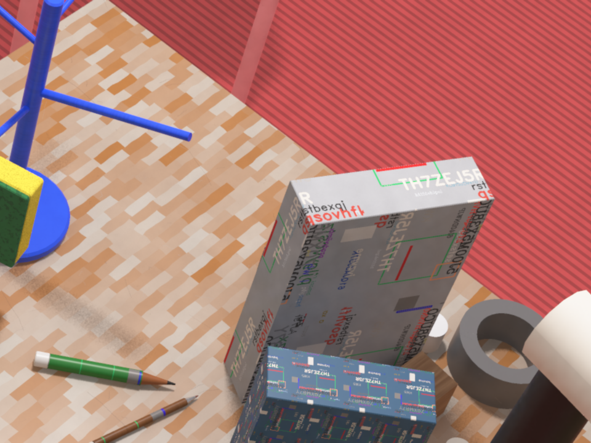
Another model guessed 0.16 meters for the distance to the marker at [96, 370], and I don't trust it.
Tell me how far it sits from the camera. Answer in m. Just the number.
2.15

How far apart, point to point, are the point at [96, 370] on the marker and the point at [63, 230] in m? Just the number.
0.19

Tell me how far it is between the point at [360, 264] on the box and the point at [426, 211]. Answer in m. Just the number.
0.09

